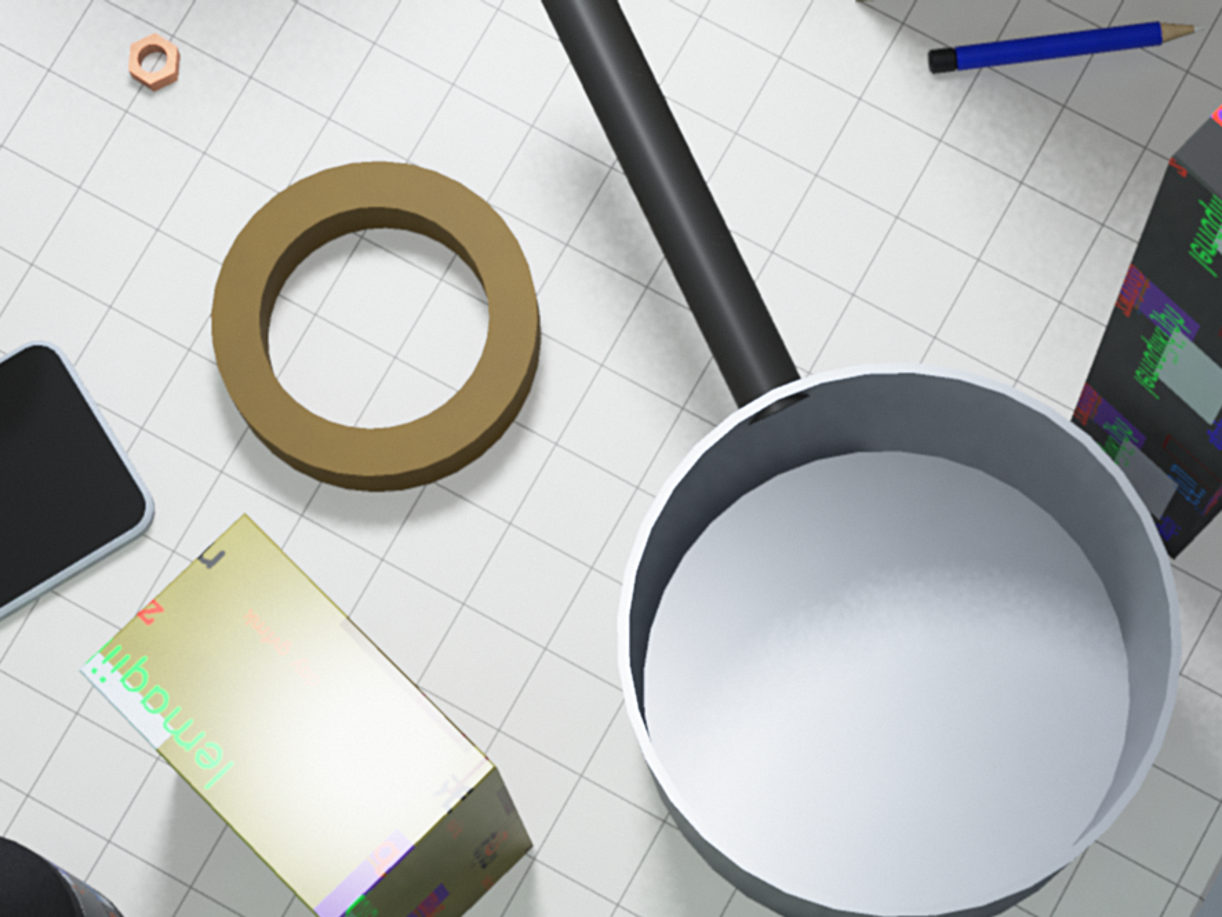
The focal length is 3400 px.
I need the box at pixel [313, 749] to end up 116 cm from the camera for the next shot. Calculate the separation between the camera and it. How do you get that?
Real size ≈ 6.4 cm
Edges: (233, 829), (398, 667)
Apparent size = sqrt((398 - 233)^2 + (829 - 667)^2) = 231 px
Depth = focal length * real size / apparent size = 3400 * 6.4 / 231 = 94.2 cm
